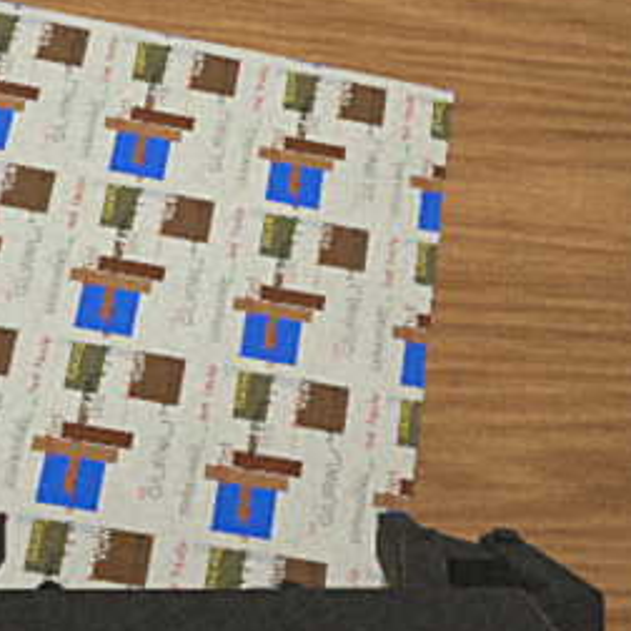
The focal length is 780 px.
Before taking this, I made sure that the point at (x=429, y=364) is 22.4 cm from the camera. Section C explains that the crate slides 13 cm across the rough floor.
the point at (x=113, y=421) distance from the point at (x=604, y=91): 18 cm
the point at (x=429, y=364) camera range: 22.4 cm
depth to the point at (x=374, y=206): 22.8 cm
